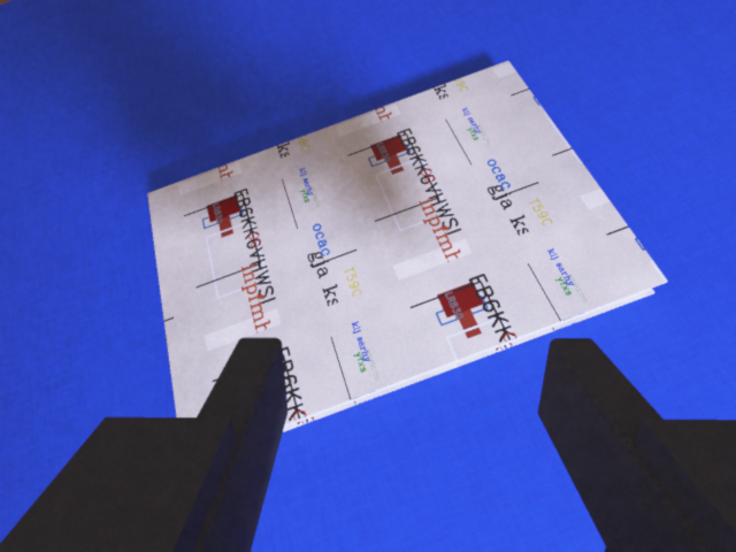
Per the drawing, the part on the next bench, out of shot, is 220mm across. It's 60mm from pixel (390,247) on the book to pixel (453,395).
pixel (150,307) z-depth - 192mm
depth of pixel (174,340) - 172mm
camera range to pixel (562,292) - 157mm
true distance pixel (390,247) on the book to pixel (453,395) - 60mm
